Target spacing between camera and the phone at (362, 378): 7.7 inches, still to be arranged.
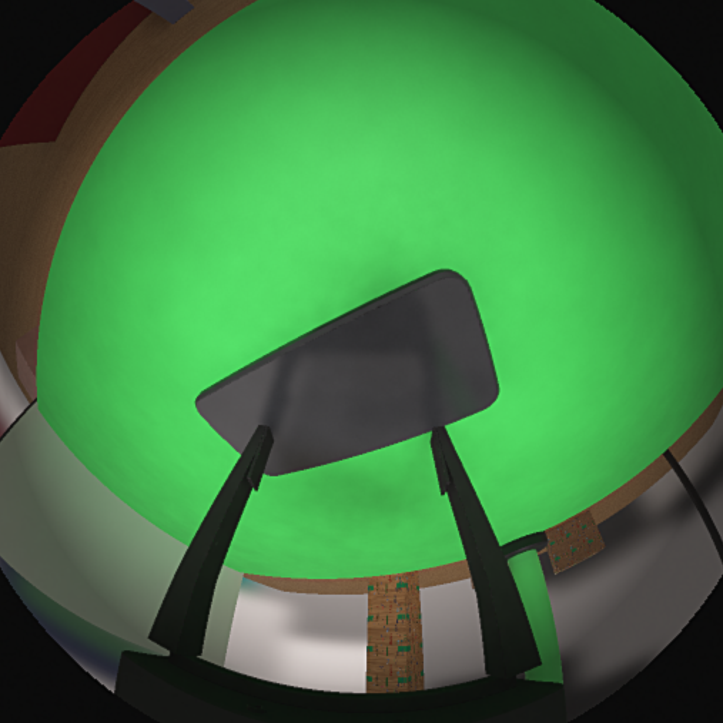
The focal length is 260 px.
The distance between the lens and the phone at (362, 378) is 4.3 inches.
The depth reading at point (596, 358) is 4.3 inches.
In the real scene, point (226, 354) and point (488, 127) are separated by 5.9 inches, point to point.
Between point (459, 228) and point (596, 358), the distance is 4.5 inches.
